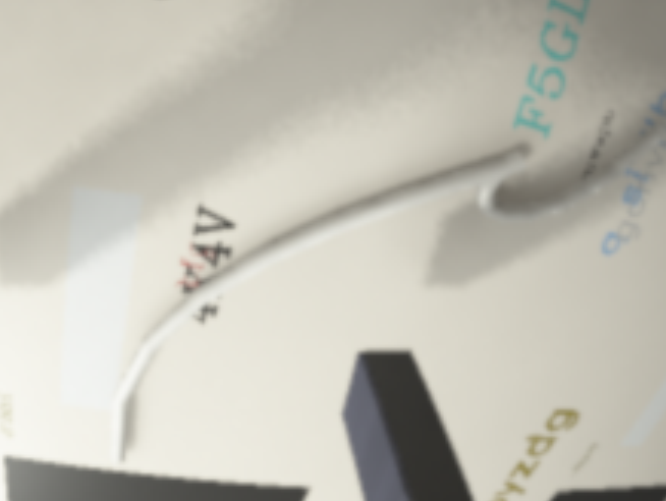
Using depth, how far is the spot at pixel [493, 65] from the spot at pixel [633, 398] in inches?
6
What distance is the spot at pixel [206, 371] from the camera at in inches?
6
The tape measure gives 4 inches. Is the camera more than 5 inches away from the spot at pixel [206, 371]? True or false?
False.
